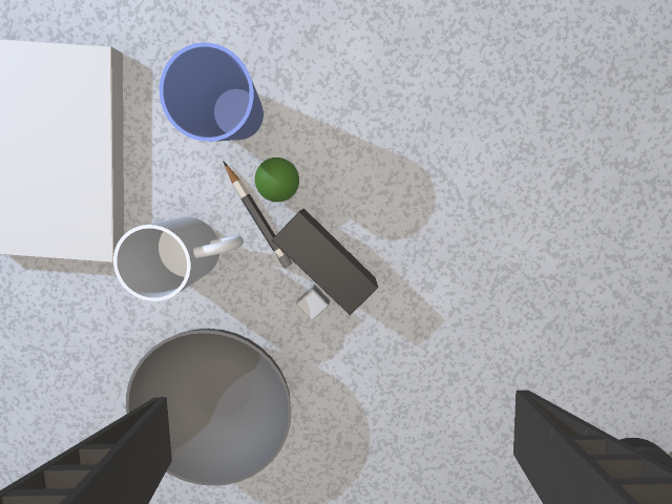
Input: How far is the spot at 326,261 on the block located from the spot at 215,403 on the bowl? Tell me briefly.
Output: Just about 21 cm.
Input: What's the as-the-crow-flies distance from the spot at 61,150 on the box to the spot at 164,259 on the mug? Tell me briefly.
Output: roughly 14 cm
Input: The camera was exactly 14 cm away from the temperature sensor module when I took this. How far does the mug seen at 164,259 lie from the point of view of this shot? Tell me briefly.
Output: About 45.4 cm.
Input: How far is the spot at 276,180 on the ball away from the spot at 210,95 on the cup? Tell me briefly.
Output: That's roughly 10.4 cm.
